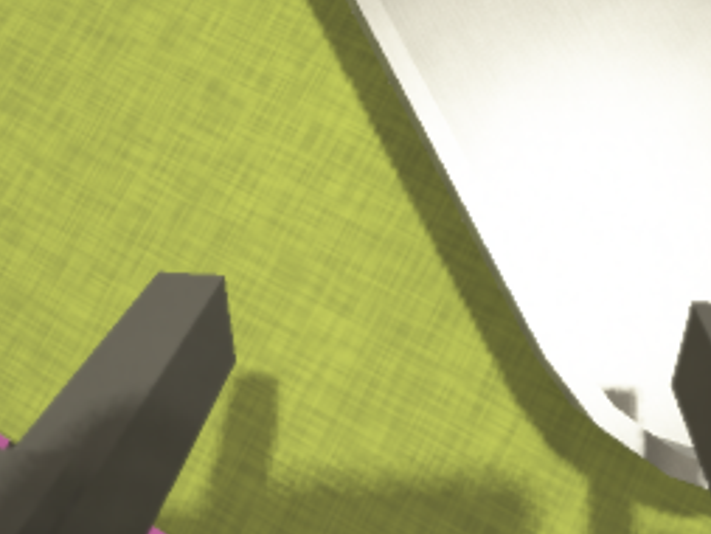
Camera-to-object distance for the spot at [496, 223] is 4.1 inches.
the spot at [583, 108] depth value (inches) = 5.5
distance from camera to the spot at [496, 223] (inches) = 4.1
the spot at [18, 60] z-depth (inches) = 6.9
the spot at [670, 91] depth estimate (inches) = 5.4
